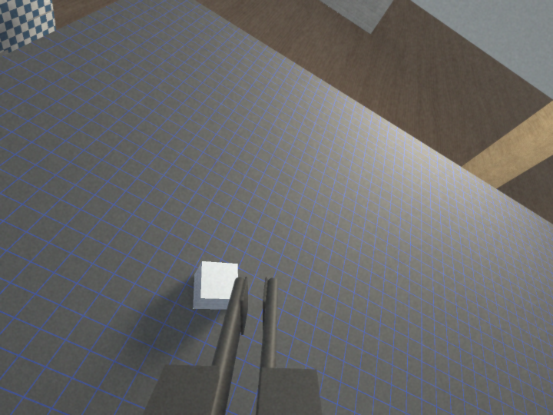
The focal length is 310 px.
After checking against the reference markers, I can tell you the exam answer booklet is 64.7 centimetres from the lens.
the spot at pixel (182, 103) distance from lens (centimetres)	38.4
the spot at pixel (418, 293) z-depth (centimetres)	37.8
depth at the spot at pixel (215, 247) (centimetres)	30.2
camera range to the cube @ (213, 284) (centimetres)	25
